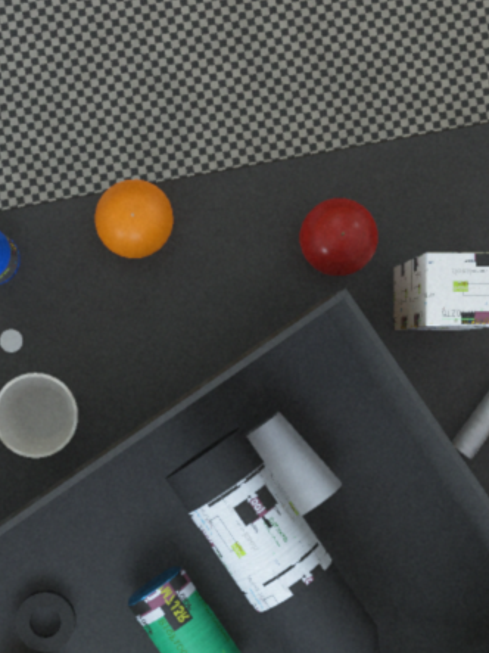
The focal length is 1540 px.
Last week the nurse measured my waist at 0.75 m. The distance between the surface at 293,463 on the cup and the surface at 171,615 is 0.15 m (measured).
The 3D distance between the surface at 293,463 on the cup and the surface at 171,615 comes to 0.15 m.
